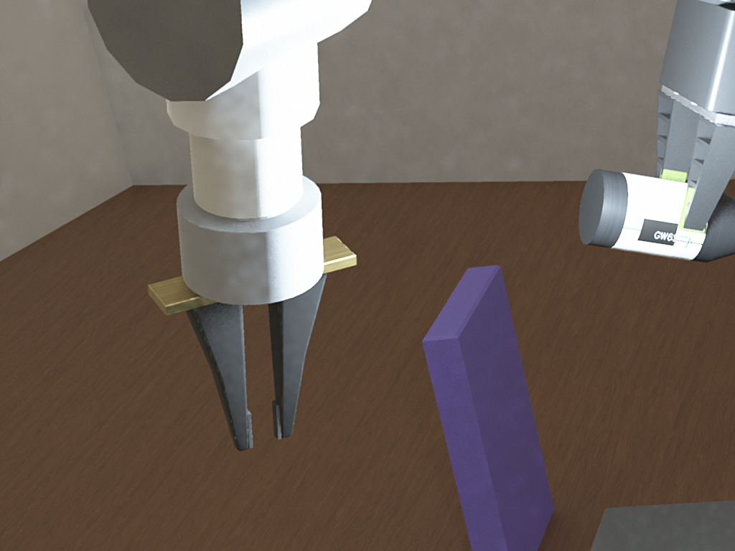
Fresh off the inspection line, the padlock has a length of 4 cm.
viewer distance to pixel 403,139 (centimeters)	449.8
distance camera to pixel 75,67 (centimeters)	489.9
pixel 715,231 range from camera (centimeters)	113.1
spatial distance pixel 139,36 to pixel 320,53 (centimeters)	368.8
